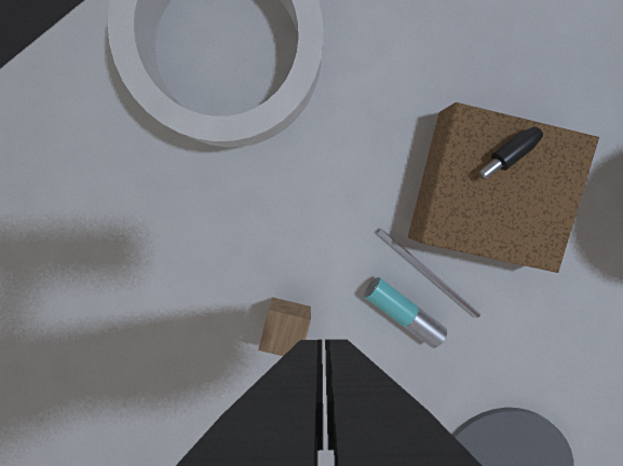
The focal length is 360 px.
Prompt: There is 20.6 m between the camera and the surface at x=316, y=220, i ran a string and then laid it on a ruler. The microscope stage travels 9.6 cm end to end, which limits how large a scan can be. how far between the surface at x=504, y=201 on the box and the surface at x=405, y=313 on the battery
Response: 7.8 cm

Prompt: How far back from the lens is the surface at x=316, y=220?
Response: It looks closer to 20.6 cm, so I'd double-check that 20.6 m.

